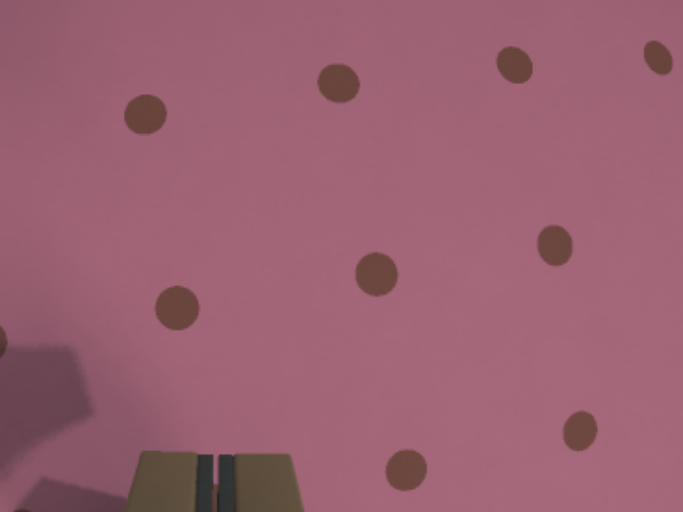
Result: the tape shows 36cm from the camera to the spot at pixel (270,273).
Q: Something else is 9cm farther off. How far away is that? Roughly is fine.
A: Going by the figure you gave, it's 45cm.
